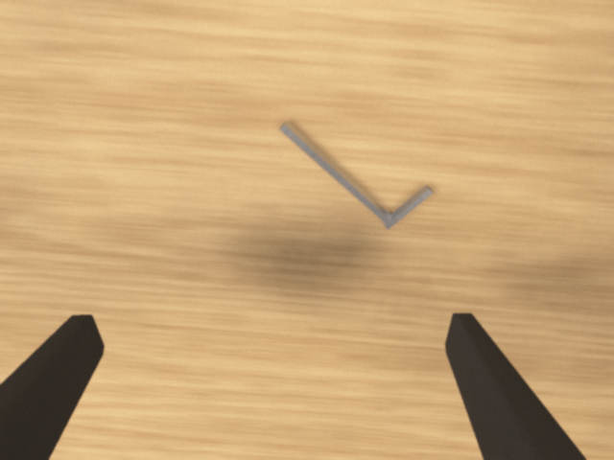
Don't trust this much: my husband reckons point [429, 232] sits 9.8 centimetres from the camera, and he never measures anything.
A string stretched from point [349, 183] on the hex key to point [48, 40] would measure 10.1 centimetres.
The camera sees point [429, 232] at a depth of 14.5 centimetres.
